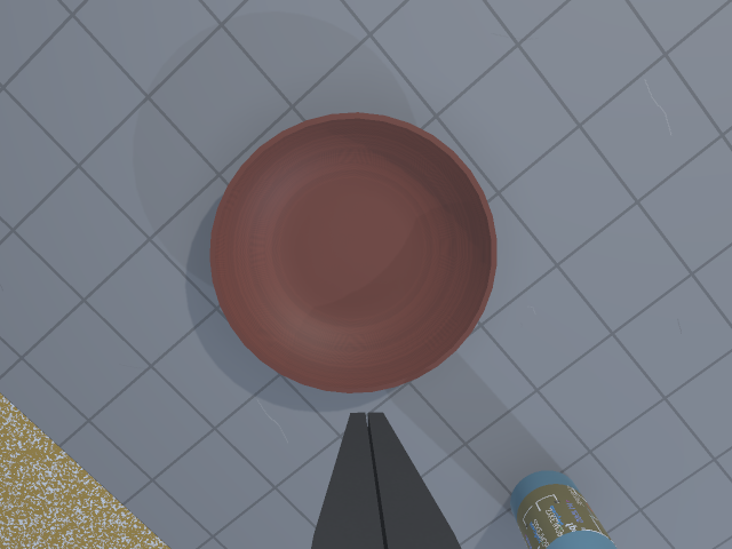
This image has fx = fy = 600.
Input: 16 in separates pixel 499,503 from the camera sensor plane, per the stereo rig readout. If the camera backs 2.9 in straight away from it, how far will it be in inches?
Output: That would be 18.9 in.
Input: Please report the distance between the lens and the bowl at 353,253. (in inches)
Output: Depth: 14 in.
